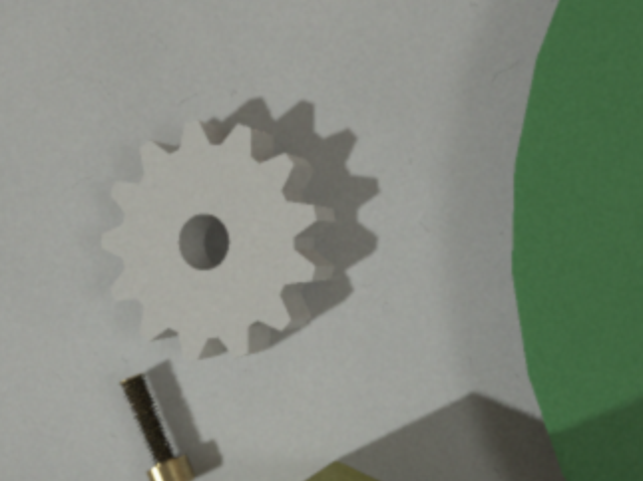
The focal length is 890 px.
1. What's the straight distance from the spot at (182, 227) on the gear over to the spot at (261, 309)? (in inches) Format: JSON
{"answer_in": 1.2}
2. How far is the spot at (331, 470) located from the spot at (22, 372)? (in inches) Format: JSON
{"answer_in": 4.1}
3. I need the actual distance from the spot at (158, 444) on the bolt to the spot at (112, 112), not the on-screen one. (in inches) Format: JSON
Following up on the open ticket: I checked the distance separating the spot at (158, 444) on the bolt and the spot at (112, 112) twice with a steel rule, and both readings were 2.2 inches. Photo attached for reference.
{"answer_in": 2.2}
